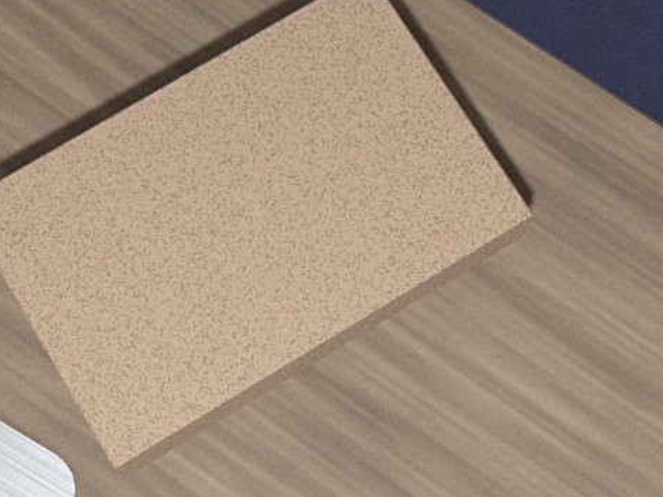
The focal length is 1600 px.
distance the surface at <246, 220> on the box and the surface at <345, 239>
3.6 cm.
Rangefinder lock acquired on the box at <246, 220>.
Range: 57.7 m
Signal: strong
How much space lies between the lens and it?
About 57.7 cm, going by the photo. Is 57.7 m a typo?
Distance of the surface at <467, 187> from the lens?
58 cm.
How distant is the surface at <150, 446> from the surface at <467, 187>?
14.6 cm.
